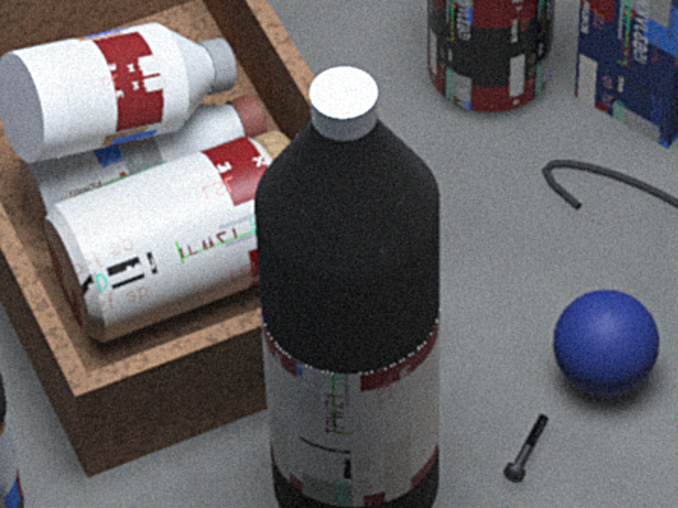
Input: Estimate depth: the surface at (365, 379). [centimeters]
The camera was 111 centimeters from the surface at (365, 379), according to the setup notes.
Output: 111 cm.
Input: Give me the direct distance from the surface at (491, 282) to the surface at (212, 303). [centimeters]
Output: 11 cm.
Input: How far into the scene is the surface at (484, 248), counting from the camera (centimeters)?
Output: 128 cm.
